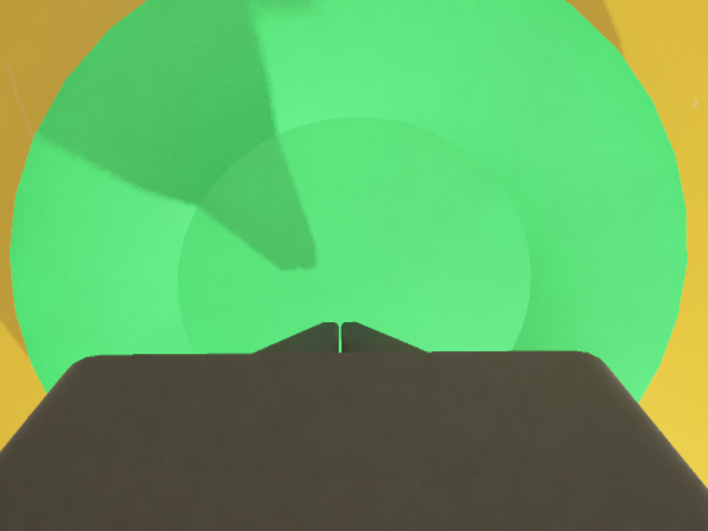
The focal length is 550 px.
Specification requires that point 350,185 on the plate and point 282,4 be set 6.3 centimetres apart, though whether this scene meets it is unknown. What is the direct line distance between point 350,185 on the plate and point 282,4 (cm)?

4.6

